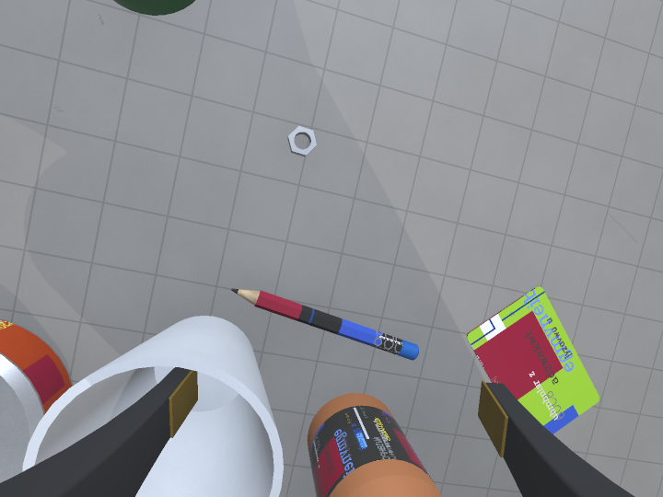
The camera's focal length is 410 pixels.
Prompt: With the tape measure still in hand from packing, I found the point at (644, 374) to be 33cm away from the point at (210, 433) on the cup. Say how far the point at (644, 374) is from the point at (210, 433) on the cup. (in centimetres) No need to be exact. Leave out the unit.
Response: 33

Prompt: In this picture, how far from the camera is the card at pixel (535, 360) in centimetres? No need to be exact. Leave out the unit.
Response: 31

